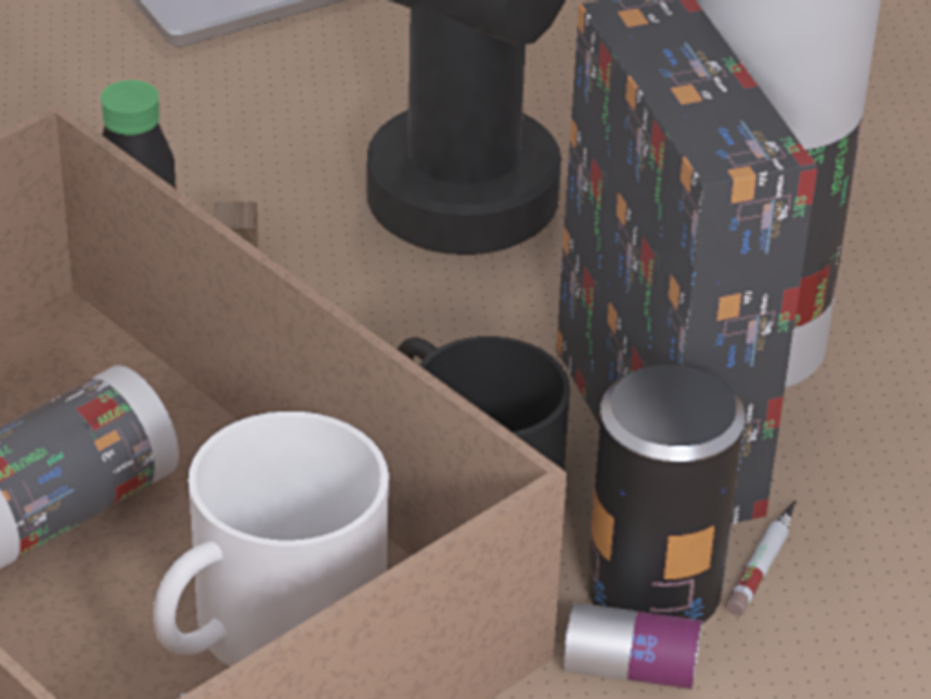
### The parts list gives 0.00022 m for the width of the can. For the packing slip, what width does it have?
0.00022 m can't be right. It looks like about 0.06 m.

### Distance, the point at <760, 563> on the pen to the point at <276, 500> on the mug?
Roughly 0.24 m.

